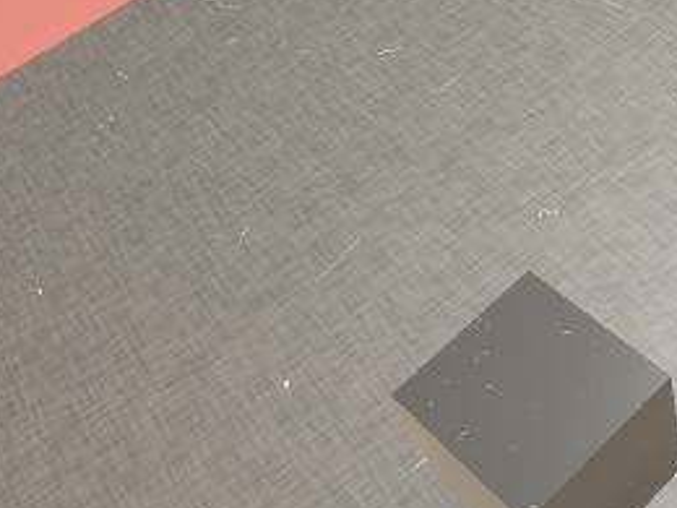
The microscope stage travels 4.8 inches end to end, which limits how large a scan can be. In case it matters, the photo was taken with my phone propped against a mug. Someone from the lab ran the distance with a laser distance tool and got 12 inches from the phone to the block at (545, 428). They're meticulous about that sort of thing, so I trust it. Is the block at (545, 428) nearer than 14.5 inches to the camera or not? yes
